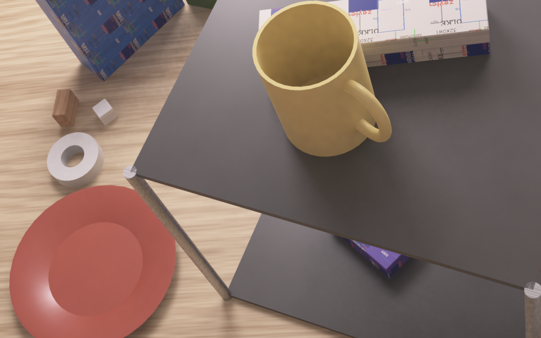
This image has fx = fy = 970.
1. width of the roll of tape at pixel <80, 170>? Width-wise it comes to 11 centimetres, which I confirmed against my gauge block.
11 centimetres.
